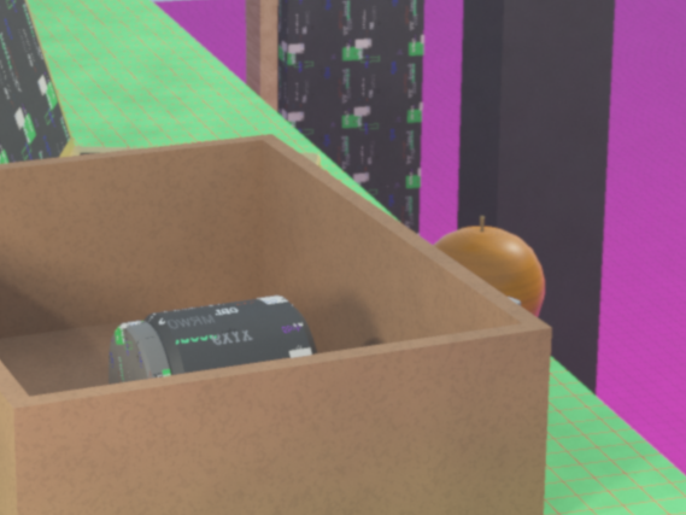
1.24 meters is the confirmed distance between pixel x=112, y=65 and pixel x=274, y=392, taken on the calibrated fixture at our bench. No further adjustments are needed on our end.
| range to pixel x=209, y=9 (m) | 6.78 |
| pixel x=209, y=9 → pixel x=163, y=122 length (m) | 4.4 |
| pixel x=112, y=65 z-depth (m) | 2.62 |
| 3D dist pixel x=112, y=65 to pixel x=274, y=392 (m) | 1.24 |
